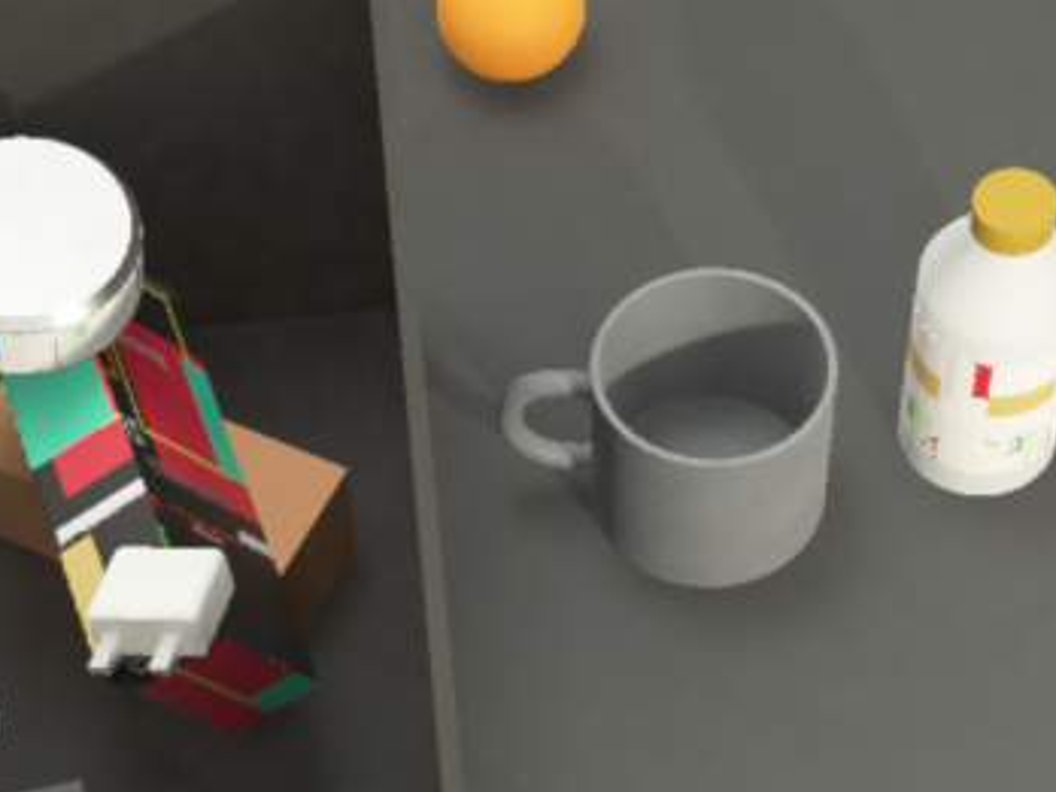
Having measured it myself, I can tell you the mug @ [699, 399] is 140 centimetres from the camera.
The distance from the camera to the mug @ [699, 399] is 140 centimetres.
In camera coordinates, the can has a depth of 123.2 centimetres.
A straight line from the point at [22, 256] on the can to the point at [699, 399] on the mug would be 33.4 centimetres long.
